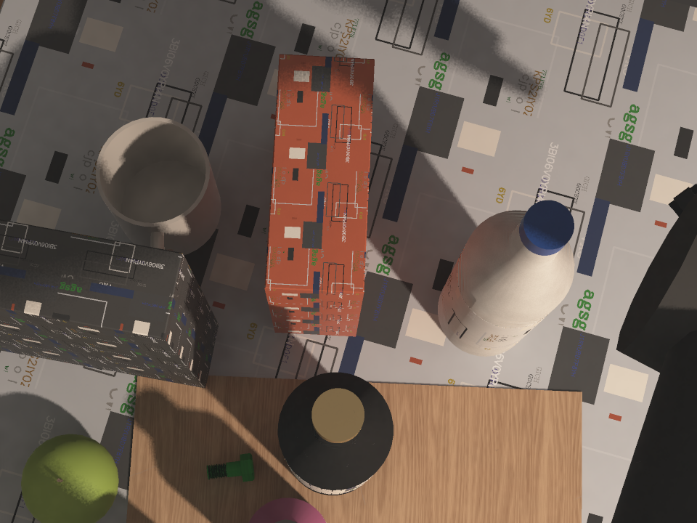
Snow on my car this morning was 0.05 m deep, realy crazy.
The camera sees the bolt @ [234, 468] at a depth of 0.99 m.
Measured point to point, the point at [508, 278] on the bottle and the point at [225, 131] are 0.35 m apart.
